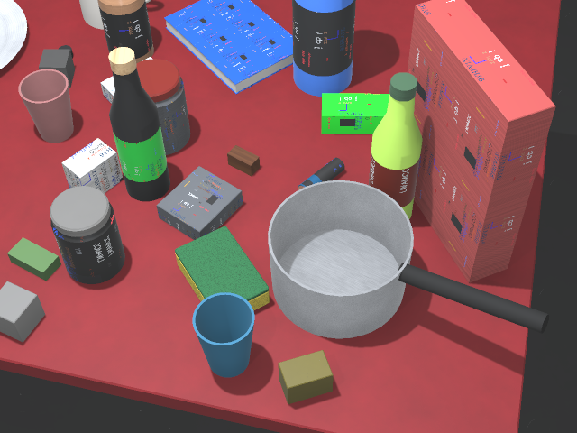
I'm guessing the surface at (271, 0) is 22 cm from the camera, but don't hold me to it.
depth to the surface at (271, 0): 148.4 cm
